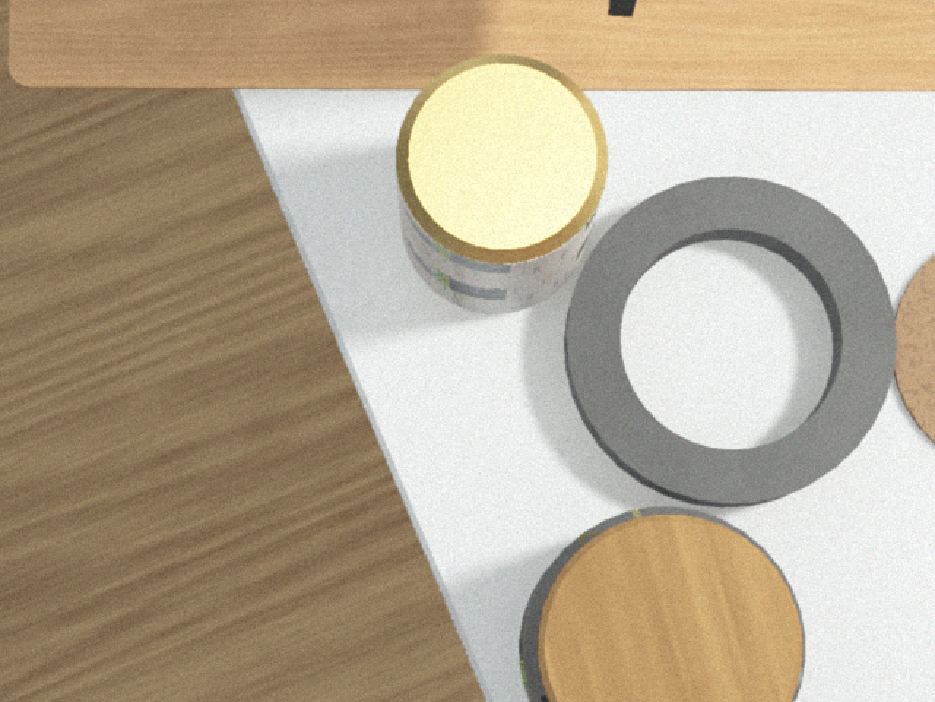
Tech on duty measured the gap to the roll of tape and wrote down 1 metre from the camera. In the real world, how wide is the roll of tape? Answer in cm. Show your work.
Depth = 100.0 cm (your figure)
Endpoints: (612, 458), (846, 224)
Apparent span = √((846 - 612)² + (458 - 224)²) = 331 px
Focal length ≈ 2740 px
Physical span = depth × apparent span / focal length = 100.0 × 331 / 2740 = 12.1 cm
